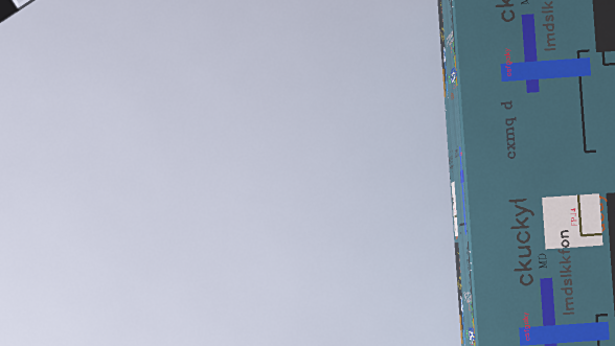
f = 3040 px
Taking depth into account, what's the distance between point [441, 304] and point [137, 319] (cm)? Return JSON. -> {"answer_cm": 9}
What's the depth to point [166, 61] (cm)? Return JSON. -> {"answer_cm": 90.3}
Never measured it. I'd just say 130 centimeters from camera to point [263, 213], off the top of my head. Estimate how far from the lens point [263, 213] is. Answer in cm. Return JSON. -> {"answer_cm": 90.2}
